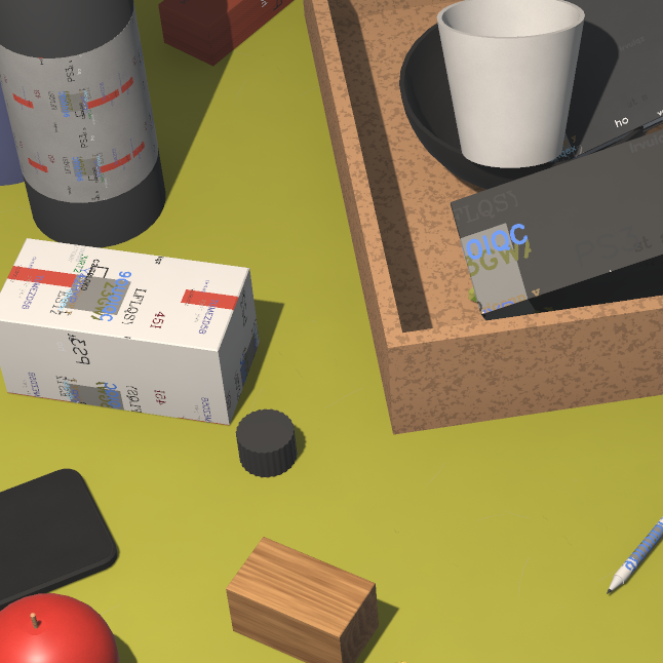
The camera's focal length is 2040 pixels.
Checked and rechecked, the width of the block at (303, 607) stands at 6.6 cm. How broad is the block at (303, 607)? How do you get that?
Real size ~ 6.6 cm (given)
No estimate is needed, so the answer is 6.6 cm.
